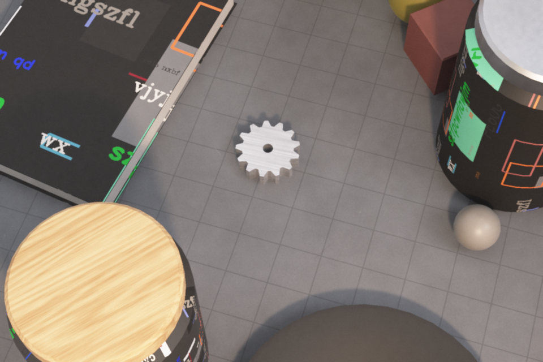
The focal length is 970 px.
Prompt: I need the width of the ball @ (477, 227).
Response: 1.1in

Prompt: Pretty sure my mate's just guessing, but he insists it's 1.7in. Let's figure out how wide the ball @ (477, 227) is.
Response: 1.1in

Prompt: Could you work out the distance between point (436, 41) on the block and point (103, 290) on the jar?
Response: 10.9in

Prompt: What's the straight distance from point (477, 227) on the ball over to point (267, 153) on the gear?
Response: 5.3in

